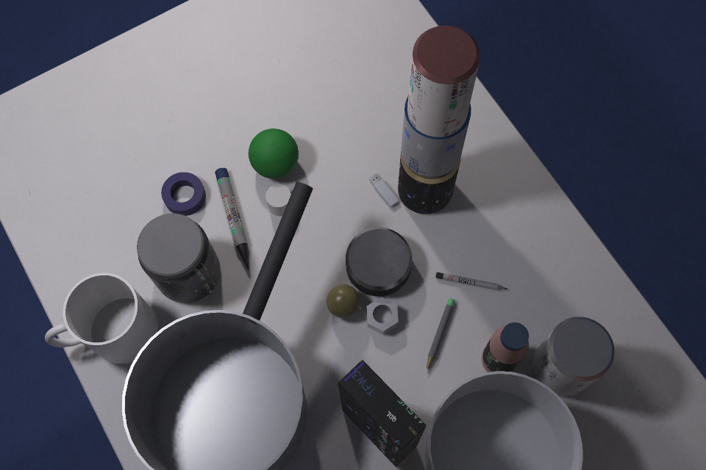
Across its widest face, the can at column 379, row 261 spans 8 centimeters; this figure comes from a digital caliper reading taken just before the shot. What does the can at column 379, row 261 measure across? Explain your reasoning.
Physical span ≈ 8.0 cm (as stated)
There's nothing to calculate: the width is 8.0 cm.
